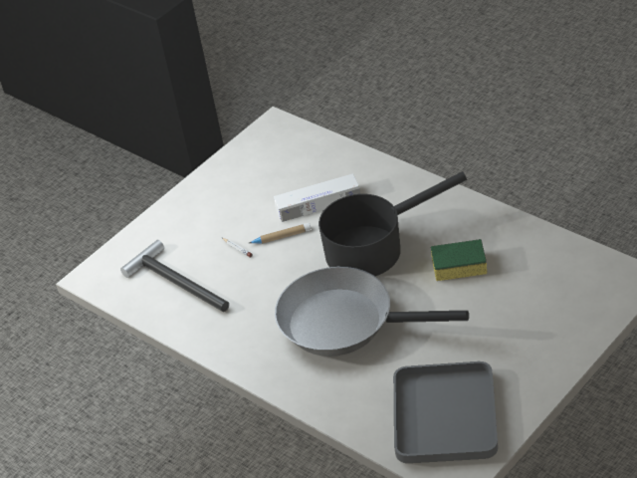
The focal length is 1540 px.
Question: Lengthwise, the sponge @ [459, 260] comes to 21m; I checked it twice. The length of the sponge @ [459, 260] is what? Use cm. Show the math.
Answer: 21m can't be right, so I'll go by the picture.
Distance from the camera: about 322.4 cm
Endpoints: (433, 263), (485, 256)
Size in pixels = sqrt((485 - 433)^2 + (263 - 256)^2) = 52 px
Physical size = distance from the camera * size in pixels / focal length = 322.4 * 52 / 1540 = 10.9 cm
